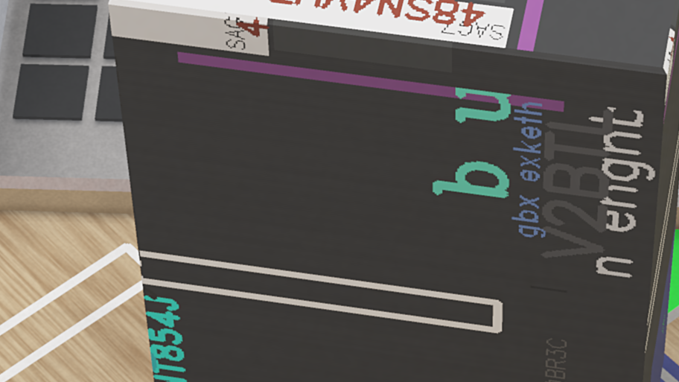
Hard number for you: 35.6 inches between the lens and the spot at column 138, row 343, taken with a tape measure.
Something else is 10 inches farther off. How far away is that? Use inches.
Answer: 45.6
